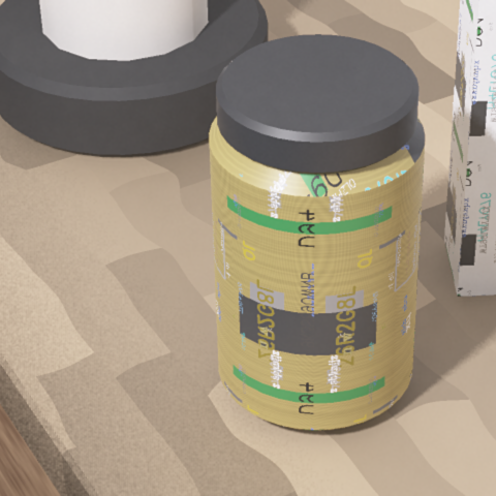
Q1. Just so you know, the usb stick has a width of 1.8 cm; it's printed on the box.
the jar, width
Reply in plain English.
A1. Roughly 7 cm.

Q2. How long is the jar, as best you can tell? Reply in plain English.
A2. Probably 13 cm.

